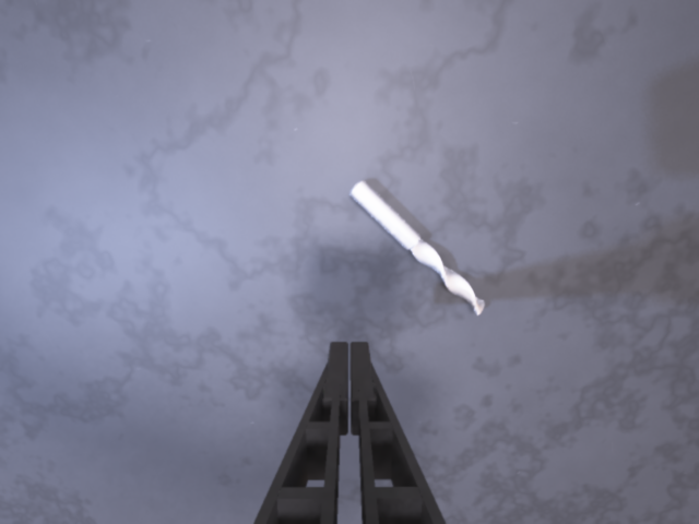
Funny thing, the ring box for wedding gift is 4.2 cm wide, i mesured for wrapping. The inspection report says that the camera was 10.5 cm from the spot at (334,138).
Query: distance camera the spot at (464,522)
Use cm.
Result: 14.8 cm
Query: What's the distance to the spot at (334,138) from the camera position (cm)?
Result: 10.5 cm
